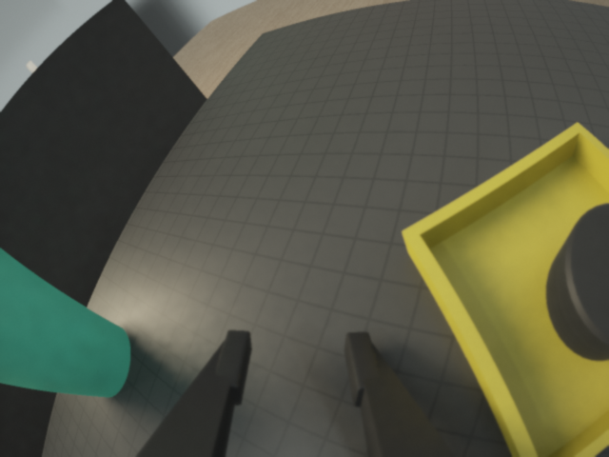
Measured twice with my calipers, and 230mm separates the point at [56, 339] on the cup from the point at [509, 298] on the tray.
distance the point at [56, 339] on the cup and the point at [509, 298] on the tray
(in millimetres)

230mm

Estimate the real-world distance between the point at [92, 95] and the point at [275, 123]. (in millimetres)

~385mm

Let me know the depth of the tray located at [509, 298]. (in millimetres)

~102mm

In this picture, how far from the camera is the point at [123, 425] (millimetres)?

~152mm

